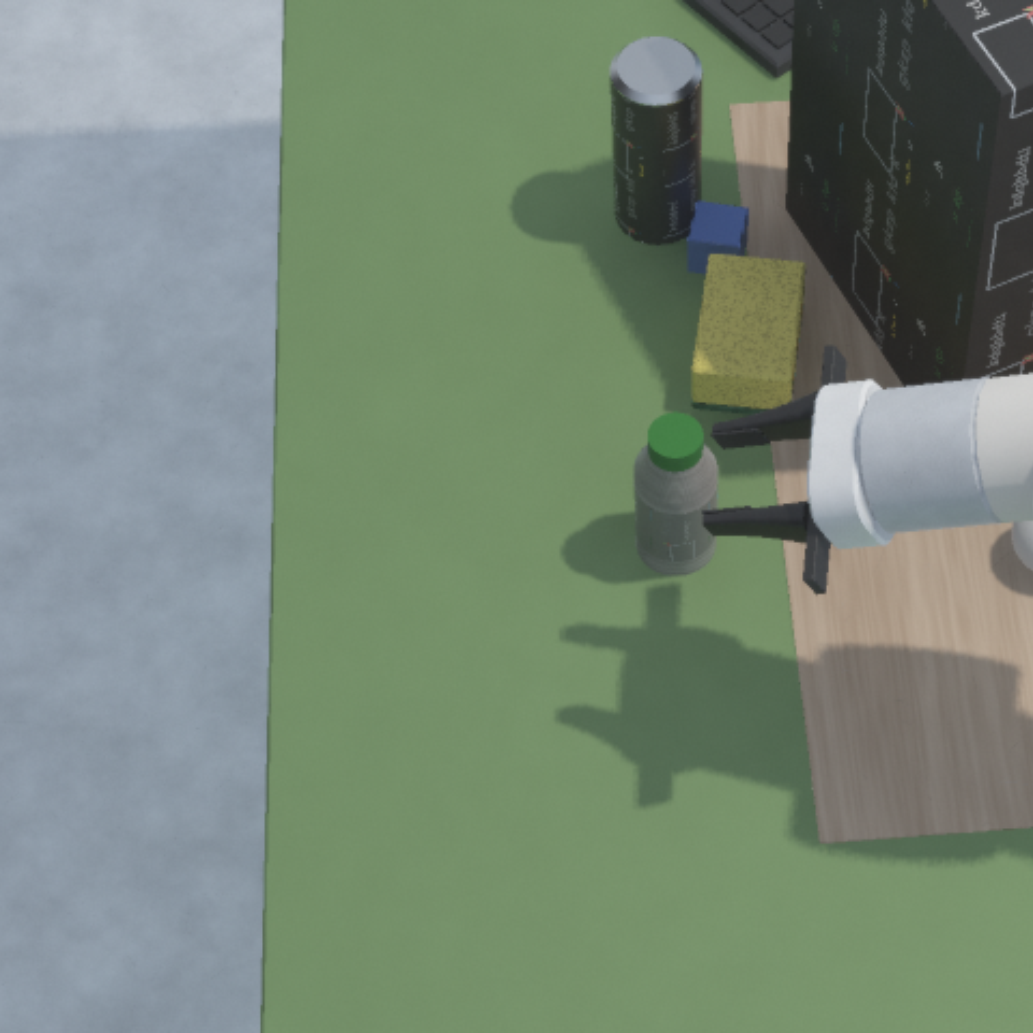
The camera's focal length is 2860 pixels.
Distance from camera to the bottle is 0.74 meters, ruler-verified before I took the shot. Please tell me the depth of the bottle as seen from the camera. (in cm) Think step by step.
Depth = 74.0 cm, as given
No estimate is needed, so the answer is 74.0 cm.
